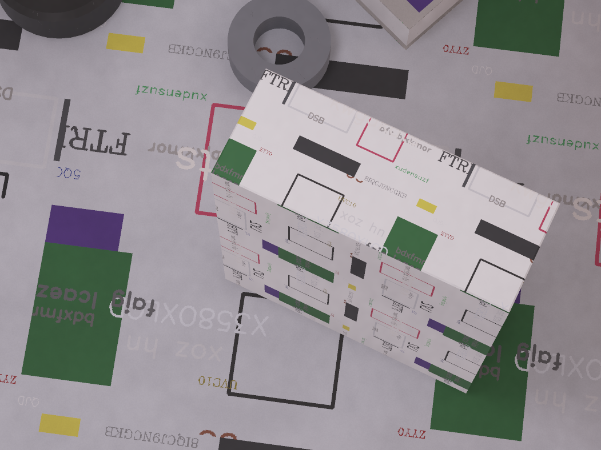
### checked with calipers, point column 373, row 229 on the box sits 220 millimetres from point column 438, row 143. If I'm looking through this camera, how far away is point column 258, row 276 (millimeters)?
897 millimetres.

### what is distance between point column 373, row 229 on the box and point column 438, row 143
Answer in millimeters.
220 millimetres.

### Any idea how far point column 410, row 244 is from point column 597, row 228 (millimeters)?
230 millimetres.

